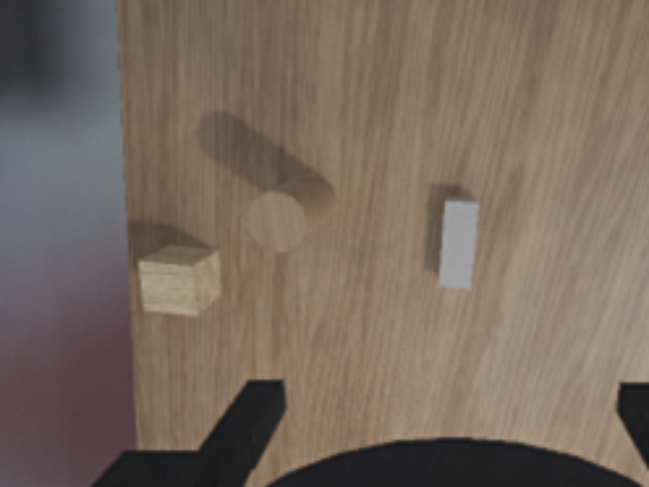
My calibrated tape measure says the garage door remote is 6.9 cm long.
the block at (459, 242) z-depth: 35.7 cm
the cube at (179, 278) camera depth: 40.7 cm
